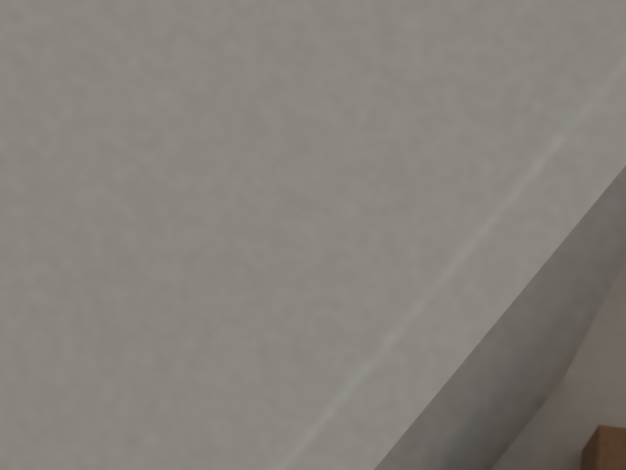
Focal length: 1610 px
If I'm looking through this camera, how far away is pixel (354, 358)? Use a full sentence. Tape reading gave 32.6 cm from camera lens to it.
The camera sees pixel (354, 358) at a depth of 32.6 cm.
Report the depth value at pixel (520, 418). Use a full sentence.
The depth of pixel (520, 418) is 57.8 cm.
